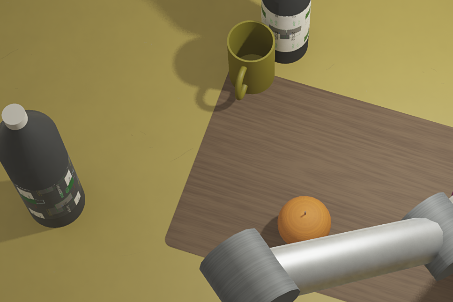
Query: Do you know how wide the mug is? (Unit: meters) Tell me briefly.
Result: The width across the mug works out to 0.07 m.
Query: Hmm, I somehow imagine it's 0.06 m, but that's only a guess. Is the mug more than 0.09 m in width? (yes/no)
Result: No.
